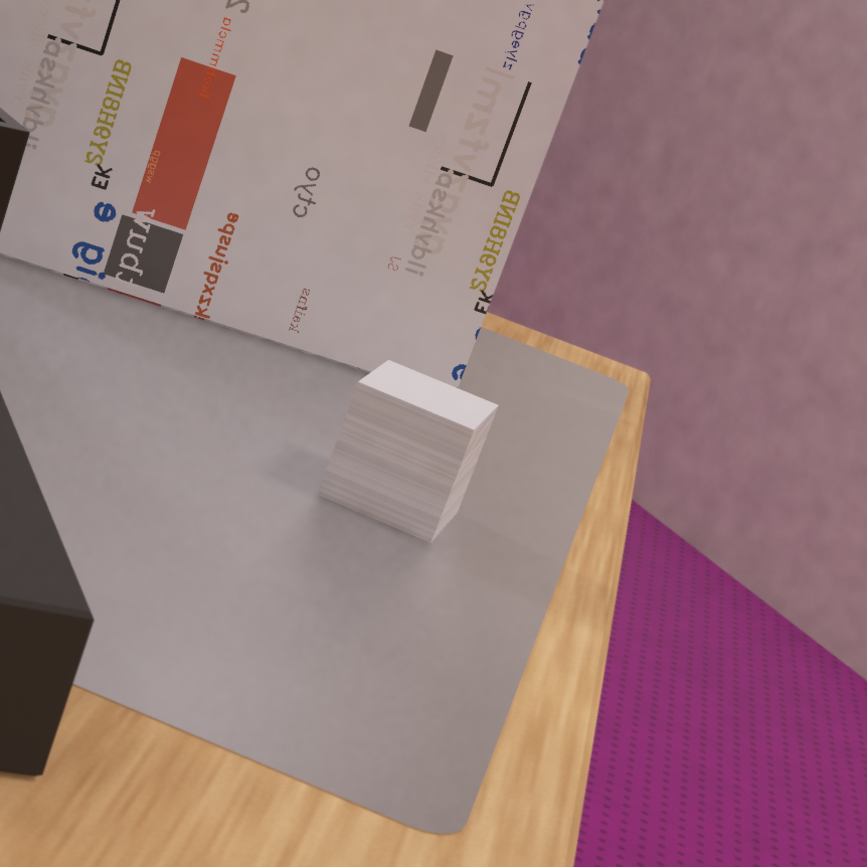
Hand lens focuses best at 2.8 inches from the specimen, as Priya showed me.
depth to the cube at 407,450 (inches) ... 18.9
